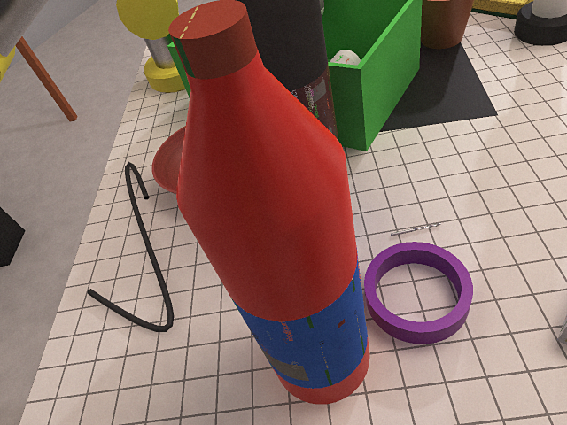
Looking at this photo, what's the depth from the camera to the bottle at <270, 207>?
Maybe 7 inches.
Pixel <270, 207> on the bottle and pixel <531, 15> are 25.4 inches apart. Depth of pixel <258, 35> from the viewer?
Depth: 14.1 inches.
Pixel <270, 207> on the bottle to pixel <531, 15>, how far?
Straight line: 25.4 inches.
